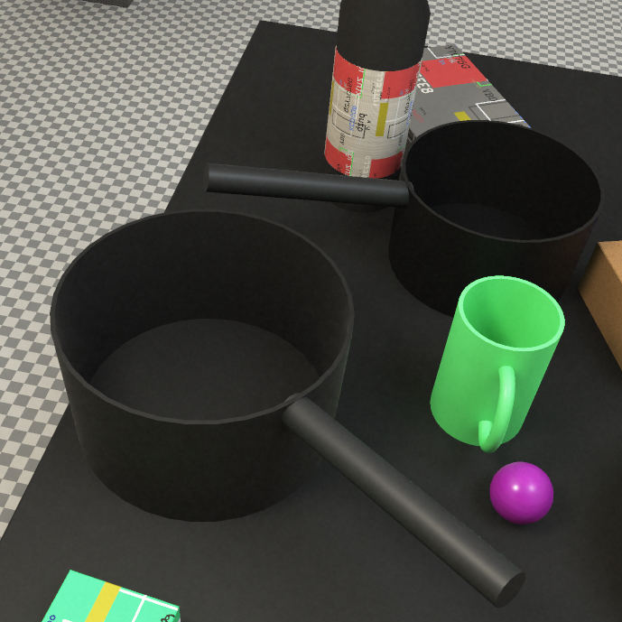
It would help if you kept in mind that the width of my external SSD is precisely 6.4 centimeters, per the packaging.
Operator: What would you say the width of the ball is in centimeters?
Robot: 4.1
